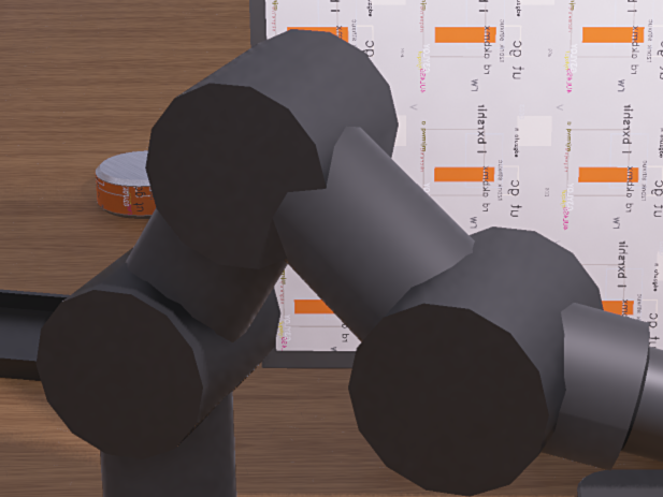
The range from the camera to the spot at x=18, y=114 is 211.7 cm.
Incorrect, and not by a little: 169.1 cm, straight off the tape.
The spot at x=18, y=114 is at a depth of 169.1 cm.
